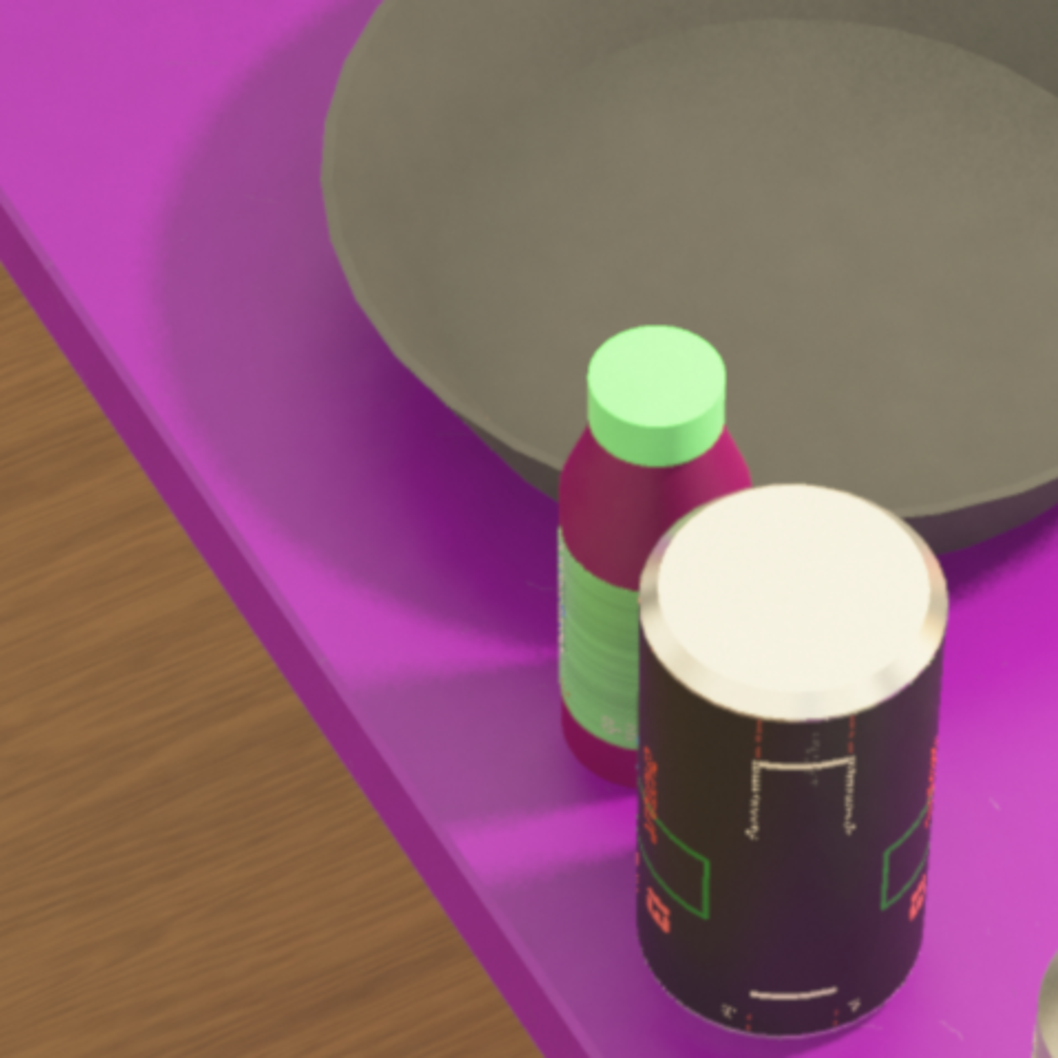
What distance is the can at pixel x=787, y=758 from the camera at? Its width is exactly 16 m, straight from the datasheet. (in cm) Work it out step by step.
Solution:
16 m can't be right, so I'll go by the picture.
True size: about 6.5 cm
Endpoints: (637, 758), (935, 763)
Size in the image = sqrt((935 - 637)^2 + (763 - 758)^2) = 298 px
Focal length: about 5650 px
Depth = focal length * true size / size in the image = 5650 * 6.5 / 298 = 123.2 cm
